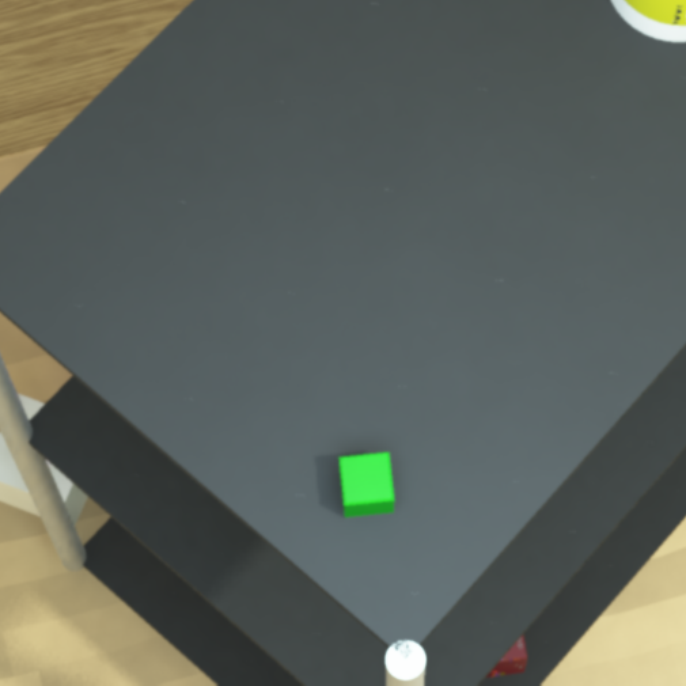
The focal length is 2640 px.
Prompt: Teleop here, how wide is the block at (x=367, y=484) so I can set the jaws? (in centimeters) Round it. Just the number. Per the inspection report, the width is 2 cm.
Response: 2

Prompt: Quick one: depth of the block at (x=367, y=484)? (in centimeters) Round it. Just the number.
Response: 105

